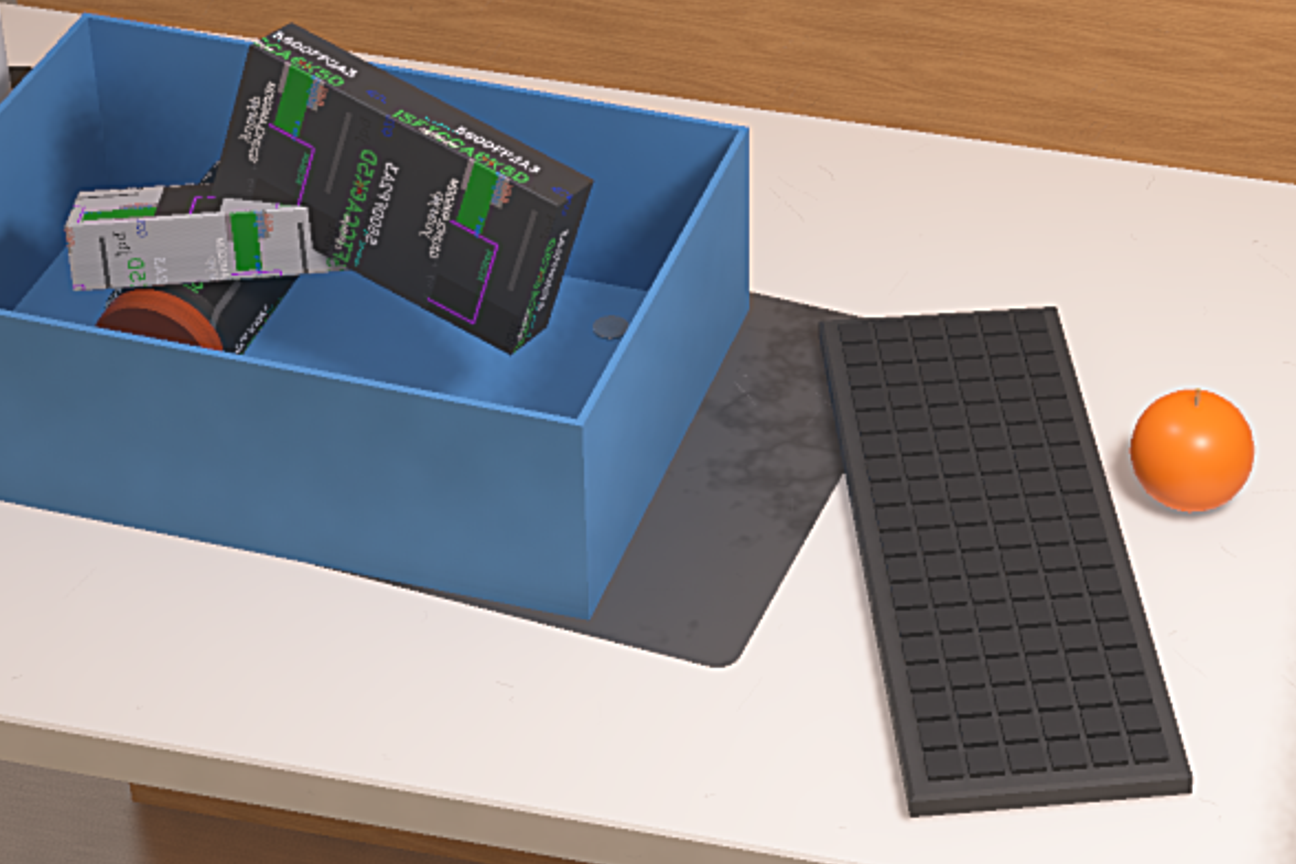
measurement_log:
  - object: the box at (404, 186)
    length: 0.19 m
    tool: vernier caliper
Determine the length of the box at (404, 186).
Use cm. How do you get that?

True size ≈ 19.0 cm (given)
No estimate is needed, so the answer is 19.0 cm.
